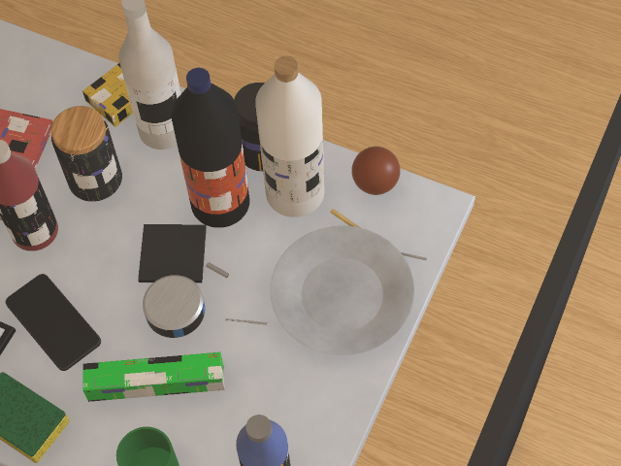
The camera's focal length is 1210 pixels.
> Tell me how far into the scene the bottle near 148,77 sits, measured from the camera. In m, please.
1.69 meters
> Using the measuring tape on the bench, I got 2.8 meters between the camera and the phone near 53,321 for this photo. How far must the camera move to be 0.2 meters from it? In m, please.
2.6 meters
